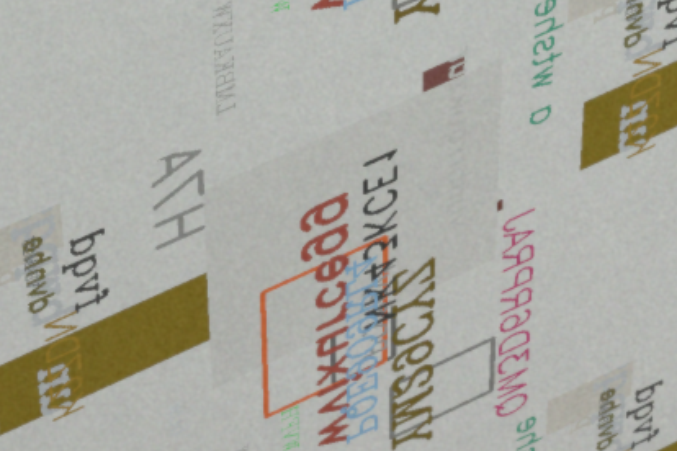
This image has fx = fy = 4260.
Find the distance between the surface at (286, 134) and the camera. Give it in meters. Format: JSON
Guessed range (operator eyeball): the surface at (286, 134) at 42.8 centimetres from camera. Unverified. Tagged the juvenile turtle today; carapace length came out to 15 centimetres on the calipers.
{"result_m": 0.532}

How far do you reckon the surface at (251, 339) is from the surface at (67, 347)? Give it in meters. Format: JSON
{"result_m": 0.03}

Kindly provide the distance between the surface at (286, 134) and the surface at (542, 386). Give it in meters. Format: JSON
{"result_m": 0.088}

